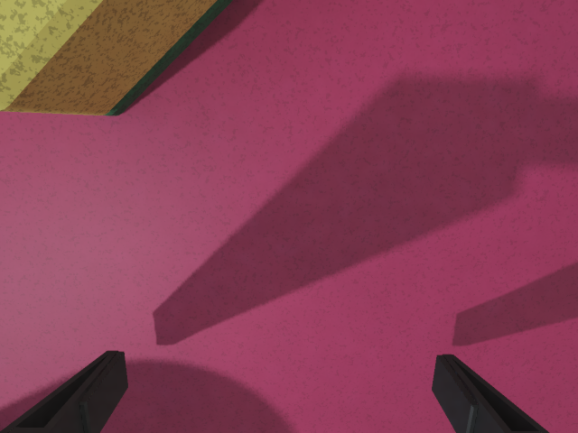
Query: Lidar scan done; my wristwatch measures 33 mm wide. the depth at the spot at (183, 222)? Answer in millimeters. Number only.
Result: 93
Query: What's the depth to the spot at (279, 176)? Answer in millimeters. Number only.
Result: 90
